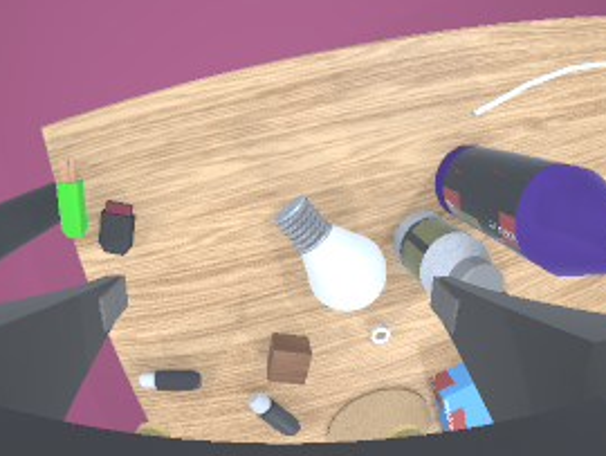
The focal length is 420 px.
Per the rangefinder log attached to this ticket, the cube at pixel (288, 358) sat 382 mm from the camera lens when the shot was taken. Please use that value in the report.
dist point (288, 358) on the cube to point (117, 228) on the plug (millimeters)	197
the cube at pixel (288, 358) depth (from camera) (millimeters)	382
